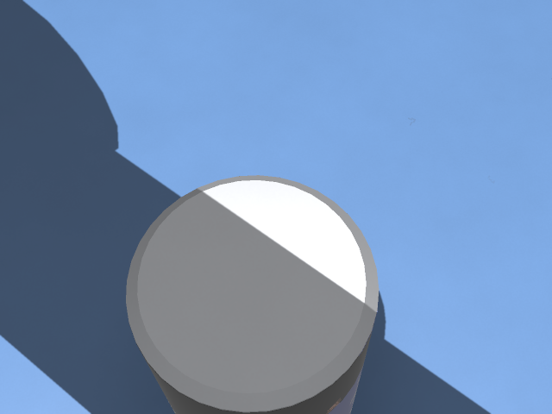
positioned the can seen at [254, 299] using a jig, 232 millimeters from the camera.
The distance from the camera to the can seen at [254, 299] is 232 millimeters.
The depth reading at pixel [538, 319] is 343 millimeters.
